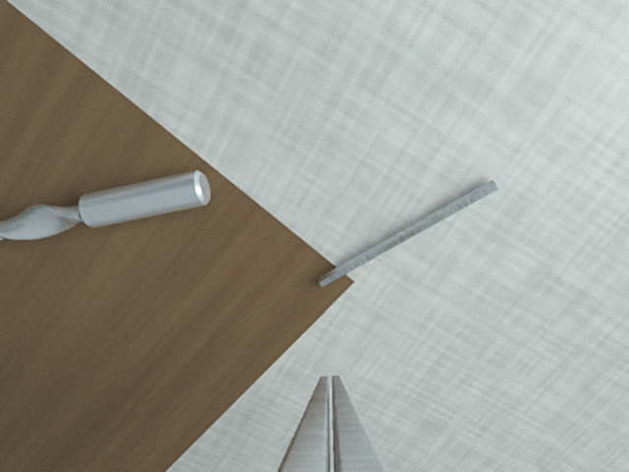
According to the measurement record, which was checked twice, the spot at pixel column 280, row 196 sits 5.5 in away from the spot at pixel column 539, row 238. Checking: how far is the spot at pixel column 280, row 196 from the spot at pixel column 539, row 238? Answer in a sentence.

The answer is 5.5 in.

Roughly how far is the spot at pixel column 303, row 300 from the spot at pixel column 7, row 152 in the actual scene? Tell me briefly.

Straight line: 6.9 in.

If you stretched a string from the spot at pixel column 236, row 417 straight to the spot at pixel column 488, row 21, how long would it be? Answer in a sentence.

It comes to 10.4 in.

